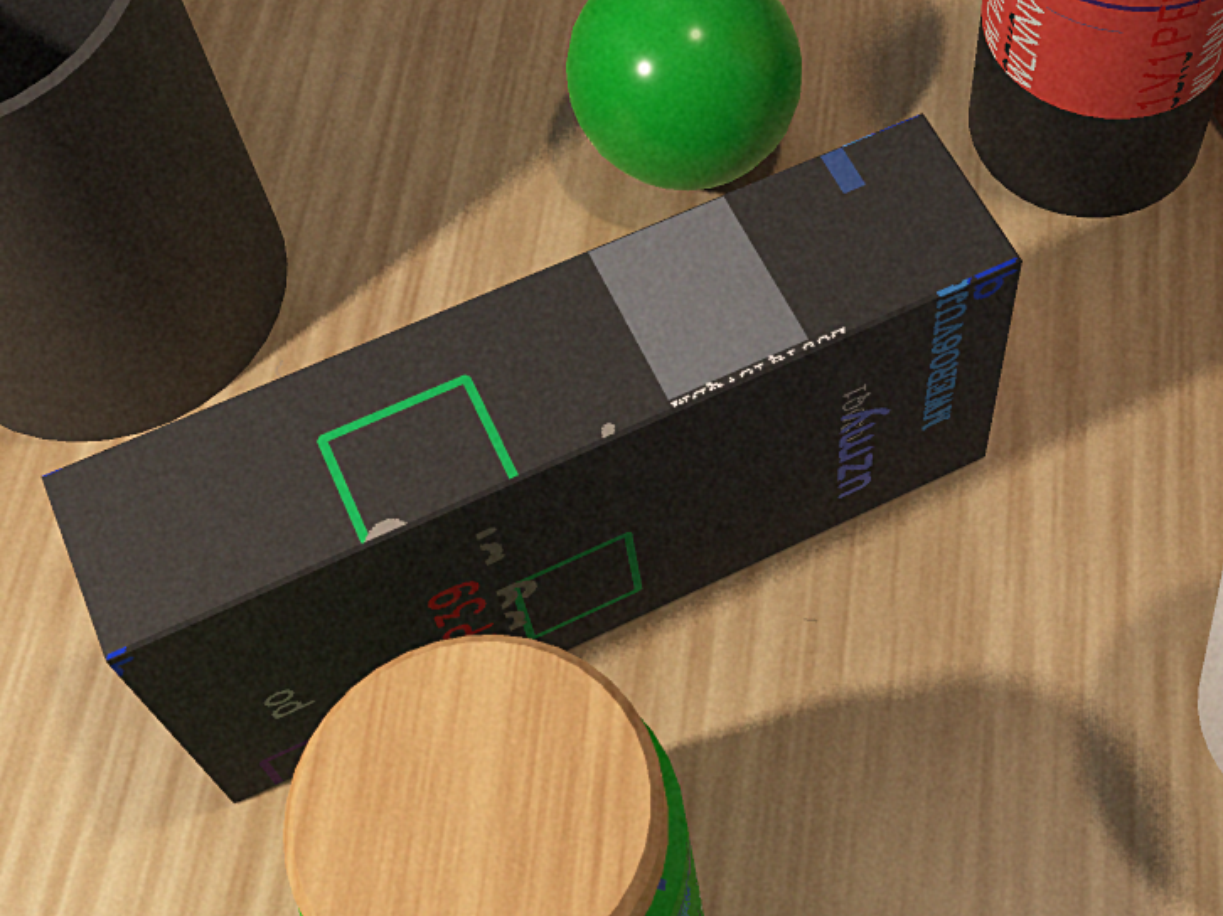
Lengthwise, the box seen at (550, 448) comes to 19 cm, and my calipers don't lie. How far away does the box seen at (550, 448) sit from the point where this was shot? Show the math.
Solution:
True span ≈ 19.0 cm, as given
Endpoints: (103, 654), (1018, 275)
Span in pixels = √((1018 - 103)² + (654 - 275)²) = 990 px
Focal length ≈ 1860 px
Distance from the camera = focal length · true span / span in pixels = 1860 · 19.0 / 990 = 35.7 cm
